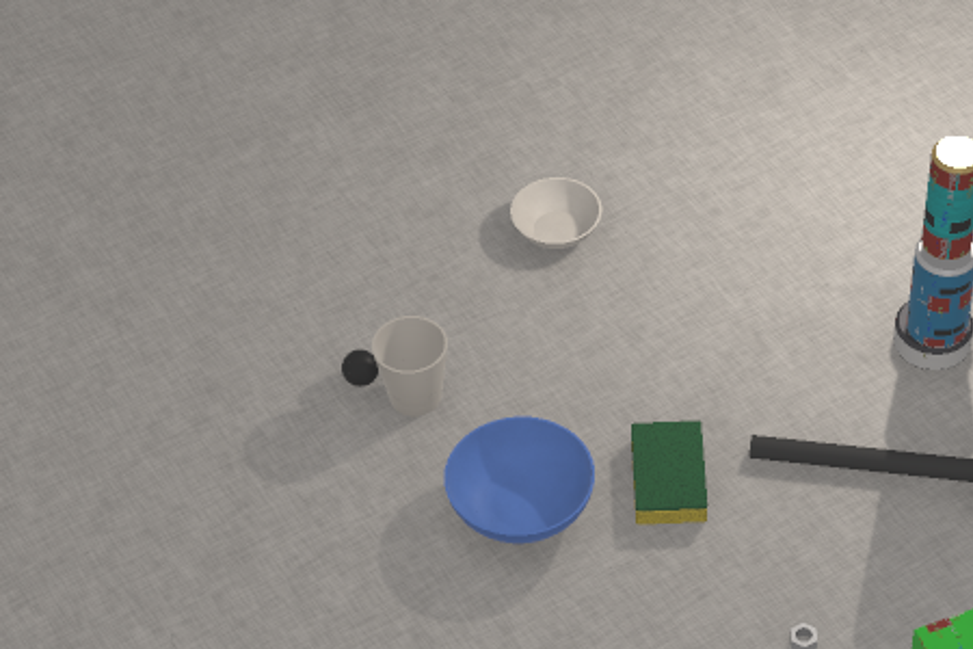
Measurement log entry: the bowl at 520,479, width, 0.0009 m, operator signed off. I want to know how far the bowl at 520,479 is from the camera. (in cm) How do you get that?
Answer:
0.0009 m can't be right, so I'll go by the picture.
Real size: about 15.3 cm
Edges: (444, 480), (593, 480)
Size in the image = 593 - 444 = 149 px
Focal length: about 2570 px
Depth = focal length * real size / size in the image = 2570 * 15.3 / 149 = 263.9 cm
